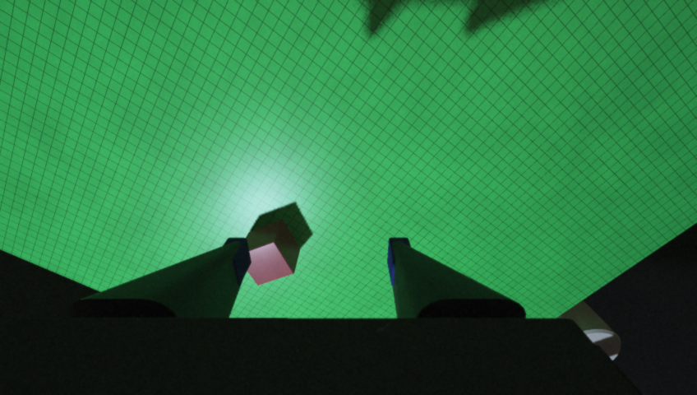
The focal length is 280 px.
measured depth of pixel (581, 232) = 12 in
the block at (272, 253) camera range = 10.4 in
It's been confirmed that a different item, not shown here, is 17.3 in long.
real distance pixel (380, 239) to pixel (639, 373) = 16.5 in
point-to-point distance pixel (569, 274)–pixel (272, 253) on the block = 13.6 in
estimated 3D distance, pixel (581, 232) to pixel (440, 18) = 10.7 in
